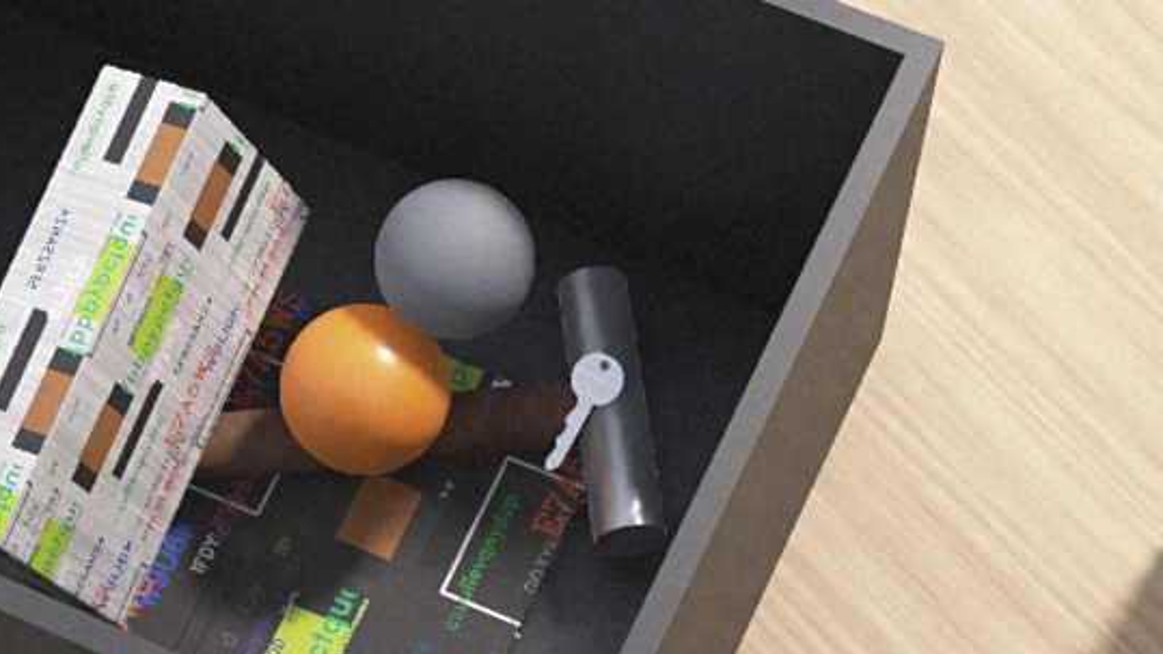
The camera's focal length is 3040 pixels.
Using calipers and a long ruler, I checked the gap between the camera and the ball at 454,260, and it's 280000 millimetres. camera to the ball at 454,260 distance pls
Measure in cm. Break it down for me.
280000 millimetres can't be right, so I'll go by the picture.
Physical size ≈ 5.5 cm
Edge pixels: (376, 260), (534, 260)
Size in the image = 534 - 376 = 158 px
Depth = focal length × physical size / size in the image = 3040 × 5.5 / 158 = 105.8 cm
